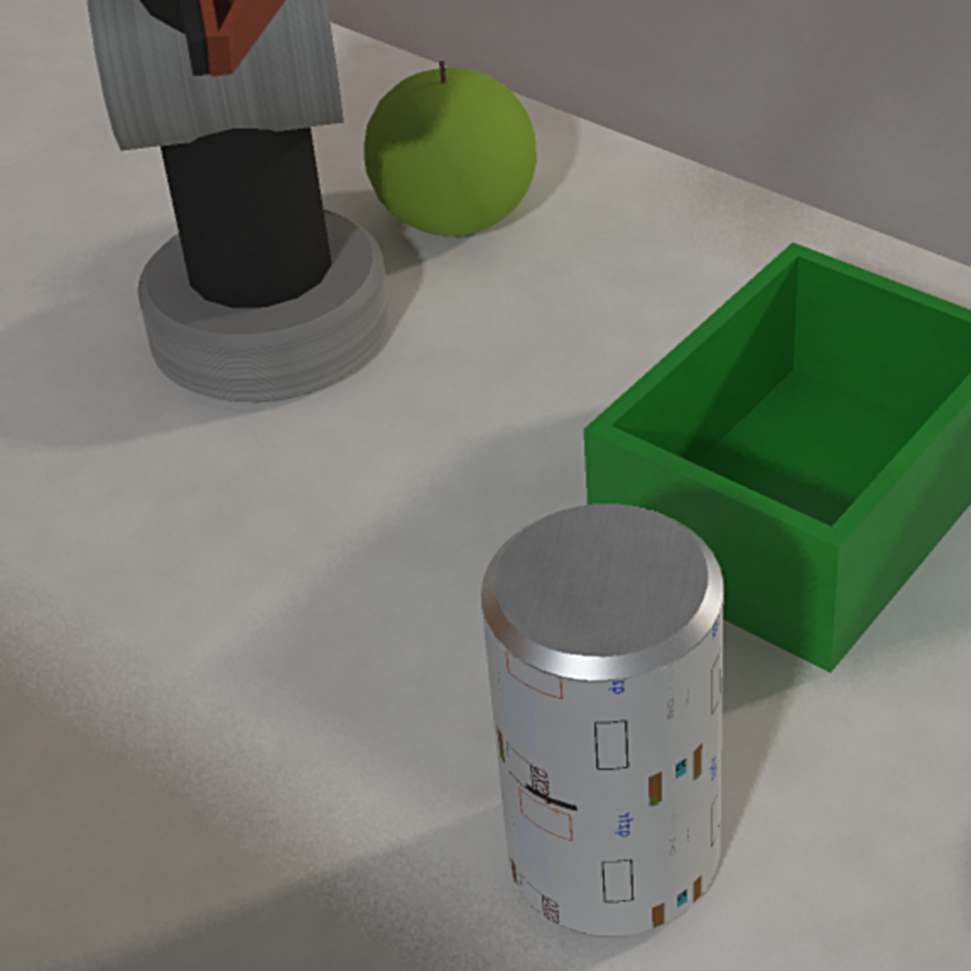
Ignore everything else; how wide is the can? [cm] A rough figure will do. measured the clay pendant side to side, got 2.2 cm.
6

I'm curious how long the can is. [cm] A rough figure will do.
13

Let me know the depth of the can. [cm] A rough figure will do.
48

